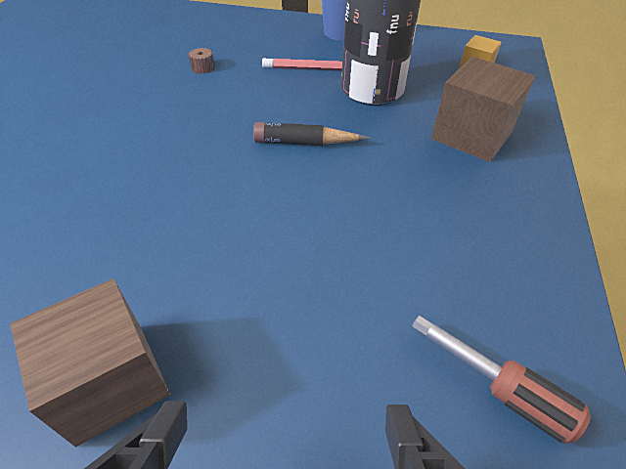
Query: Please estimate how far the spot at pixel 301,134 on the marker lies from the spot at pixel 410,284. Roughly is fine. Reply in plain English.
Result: roughly 17 cm
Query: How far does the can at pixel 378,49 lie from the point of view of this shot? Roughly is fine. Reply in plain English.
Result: Maybe 40 cm.
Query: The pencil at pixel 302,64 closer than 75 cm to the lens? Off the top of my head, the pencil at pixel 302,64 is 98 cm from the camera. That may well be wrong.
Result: Yes.
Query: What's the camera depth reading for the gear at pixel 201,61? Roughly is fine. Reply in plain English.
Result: About 48 cm from the camera.
